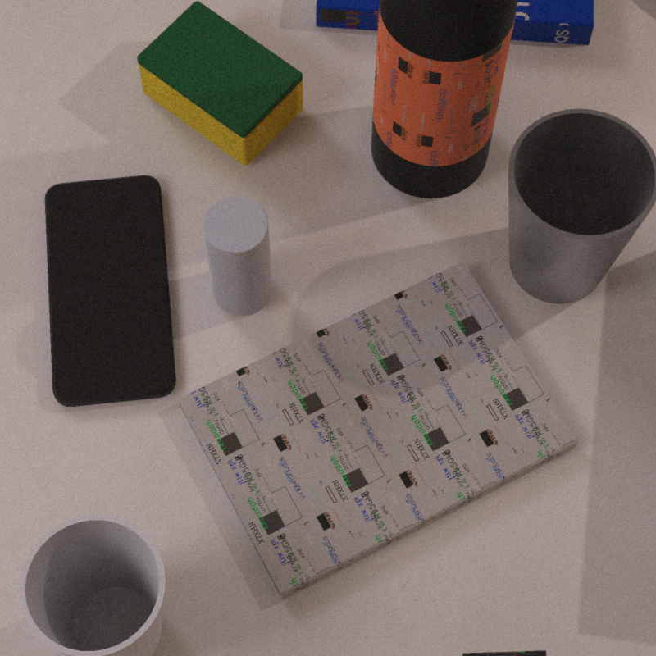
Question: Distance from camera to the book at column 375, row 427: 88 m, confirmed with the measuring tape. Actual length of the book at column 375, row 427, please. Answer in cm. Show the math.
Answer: 88 m can't be right, so I'll go by the picture.
Depth: about 87.8 cm
Endpoints: (230, 499), (518, 349)
Apparent size = sqrt((518 - 230)^2 + (499 - 349)^2) = 325 px
Focal length: about 1500 px
Real size = depth * apparent size / focal length = 87.8 * 325 / 1500 = 19.0 cm
